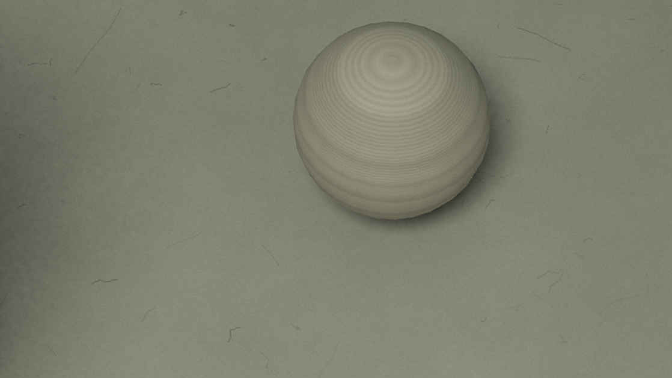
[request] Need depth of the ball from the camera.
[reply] I'd say 299 mm.
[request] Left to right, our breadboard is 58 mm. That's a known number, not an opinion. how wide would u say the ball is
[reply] Maybe 41 mm.
